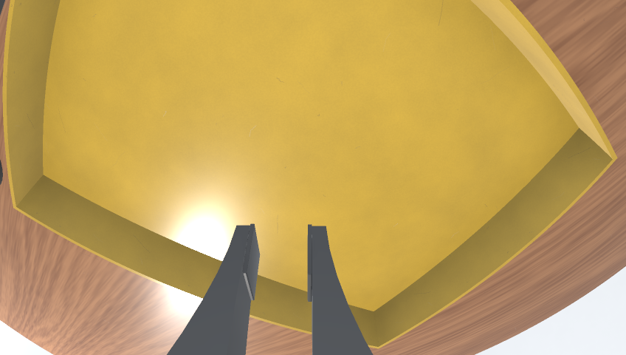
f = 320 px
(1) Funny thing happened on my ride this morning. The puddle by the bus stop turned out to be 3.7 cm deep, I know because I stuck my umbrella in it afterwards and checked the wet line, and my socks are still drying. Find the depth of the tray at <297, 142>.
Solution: Roughly 17.4 cm.
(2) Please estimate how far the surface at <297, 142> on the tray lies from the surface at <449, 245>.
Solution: Somewhere around 14.4 cm.
